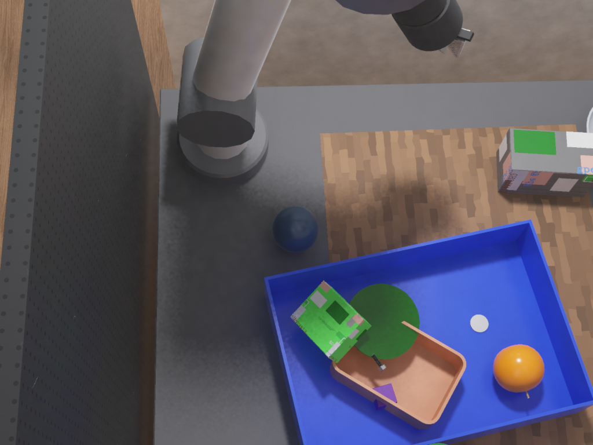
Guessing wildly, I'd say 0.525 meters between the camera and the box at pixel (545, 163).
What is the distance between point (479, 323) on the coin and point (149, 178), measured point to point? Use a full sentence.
The segment joining point (479, 323) on the coin and point (149, 178) has a length of 0.527 meters.
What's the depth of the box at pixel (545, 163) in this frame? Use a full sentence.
The camera sees the box at pixel (545, 163) at a depth of 1.225 meters.
